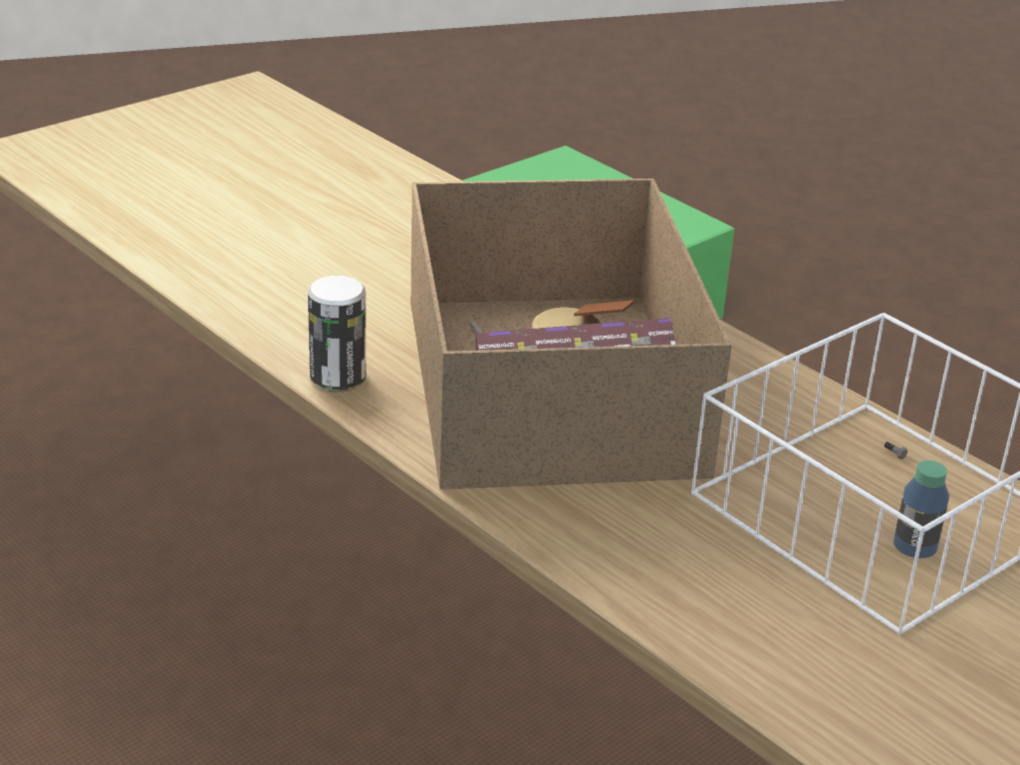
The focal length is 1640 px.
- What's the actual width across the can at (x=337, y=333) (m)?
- 0.06 m
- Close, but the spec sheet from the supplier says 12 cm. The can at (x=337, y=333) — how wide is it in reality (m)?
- 0.12 m
